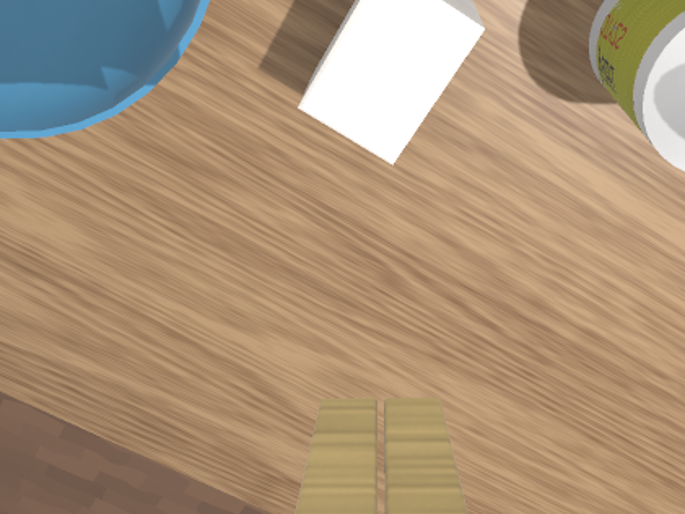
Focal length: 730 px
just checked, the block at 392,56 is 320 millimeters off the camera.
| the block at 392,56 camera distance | 320 millimeters |
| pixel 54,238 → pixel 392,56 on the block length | 257 millimeters |
